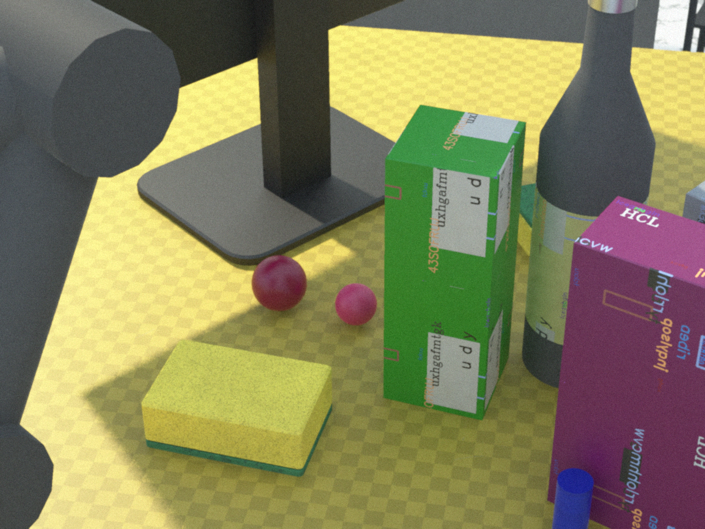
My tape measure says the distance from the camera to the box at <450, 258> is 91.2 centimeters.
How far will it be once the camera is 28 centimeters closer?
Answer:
That would be 63.2 centimeters.
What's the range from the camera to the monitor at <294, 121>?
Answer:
That's 116.5 centimeters.
